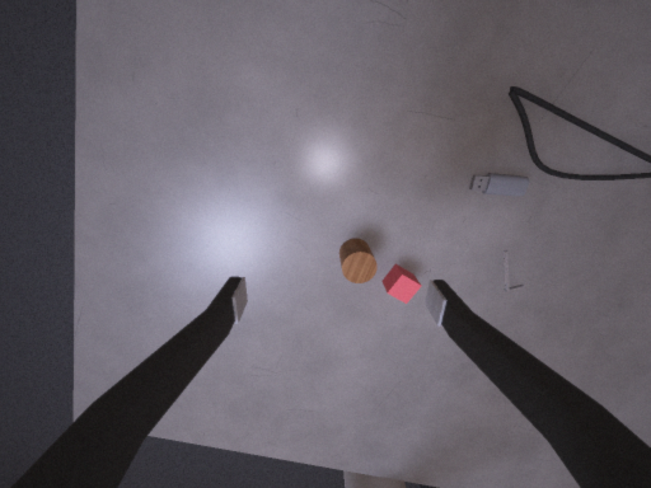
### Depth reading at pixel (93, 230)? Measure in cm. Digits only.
24

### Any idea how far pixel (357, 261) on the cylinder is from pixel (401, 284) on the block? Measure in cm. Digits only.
5

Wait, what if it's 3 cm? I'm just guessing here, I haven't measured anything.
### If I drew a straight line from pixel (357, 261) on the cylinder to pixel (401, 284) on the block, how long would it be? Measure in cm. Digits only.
5

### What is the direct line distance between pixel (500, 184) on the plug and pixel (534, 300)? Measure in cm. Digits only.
14

